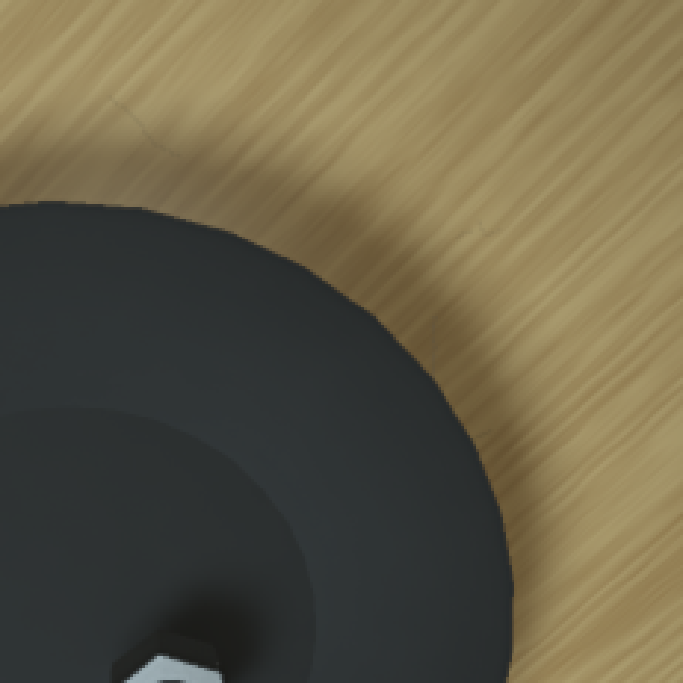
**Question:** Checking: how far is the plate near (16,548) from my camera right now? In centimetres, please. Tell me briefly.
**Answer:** 18.3 cm from the camera.

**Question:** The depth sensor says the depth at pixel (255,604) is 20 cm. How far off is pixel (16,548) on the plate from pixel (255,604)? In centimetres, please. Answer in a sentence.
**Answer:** I get 5.9 cm.

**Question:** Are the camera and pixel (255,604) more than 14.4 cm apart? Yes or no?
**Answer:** yes

